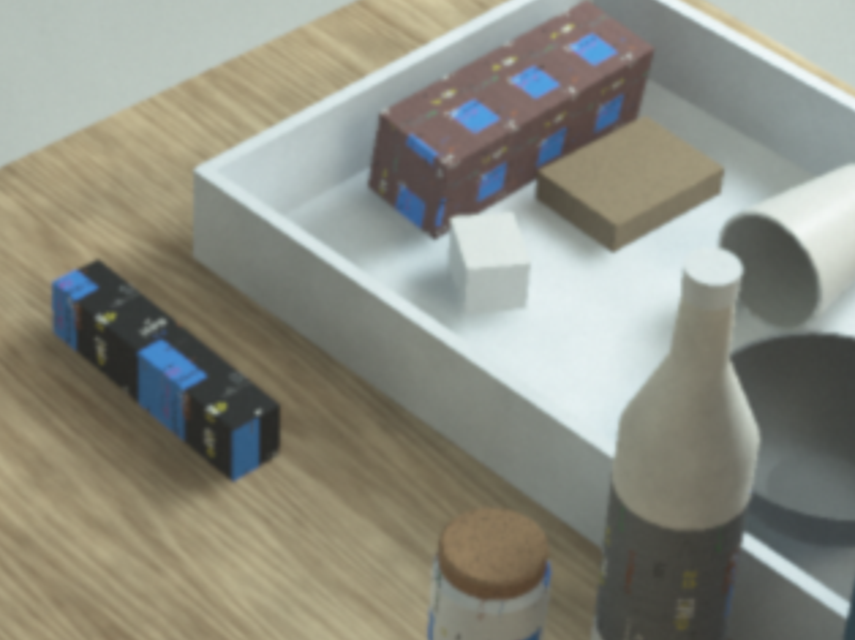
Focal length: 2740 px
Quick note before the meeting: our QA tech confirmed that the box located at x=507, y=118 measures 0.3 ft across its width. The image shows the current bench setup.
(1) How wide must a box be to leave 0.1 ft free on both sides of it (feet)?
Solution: 0.5 ft
